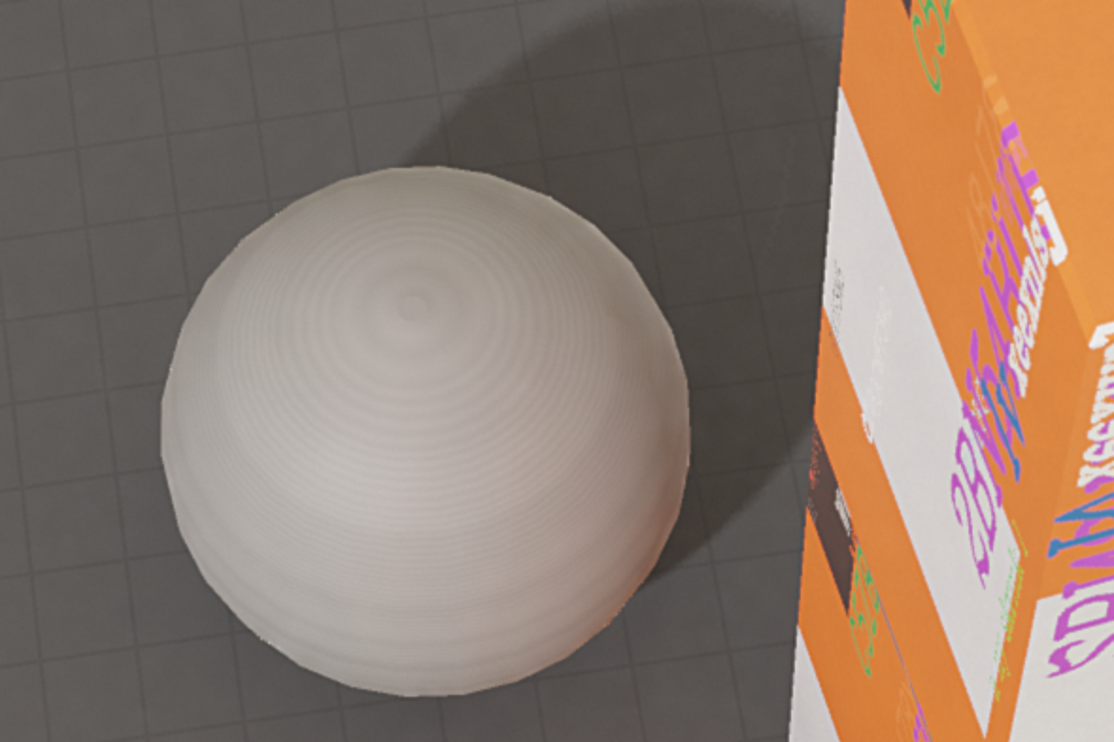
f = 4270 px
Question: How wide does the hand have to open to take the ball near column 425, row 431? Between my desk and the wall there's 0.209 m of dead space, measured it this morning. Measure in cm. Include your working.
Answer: Depth ~ 44.8 cm
Edge pixels: (163, 431), (688, 431)
Apparent size = 688 - 163 = 525 px
True size = depth * apparent size / focal length = 44.8 * 525 / 4270 = 5.5 cm
